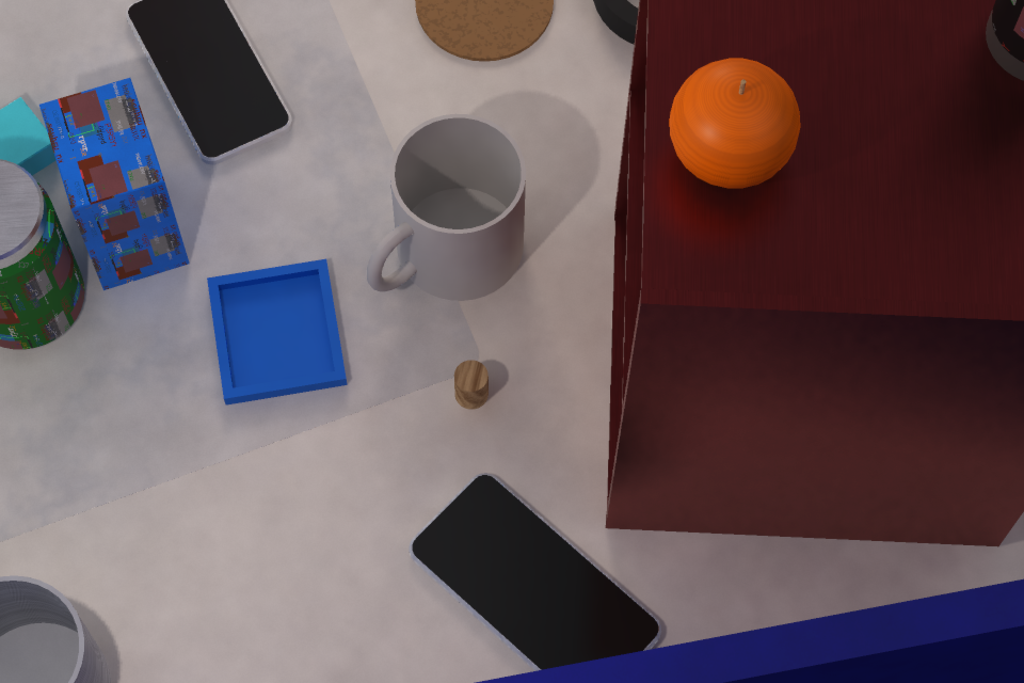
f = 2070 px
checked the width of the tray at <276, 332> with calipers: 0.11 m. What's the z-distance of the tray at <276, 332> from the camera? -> Along the camera's viewing axis, the tray at <276, 332> is 1.87 m out.
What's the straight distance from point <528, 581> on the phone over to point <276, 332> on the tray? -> In the real scene, point <528, 581> on the phone and point <276, 332> on the tray are separated by 0.33 m, point to point.
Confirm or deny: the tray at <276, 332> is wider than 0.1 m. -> yes
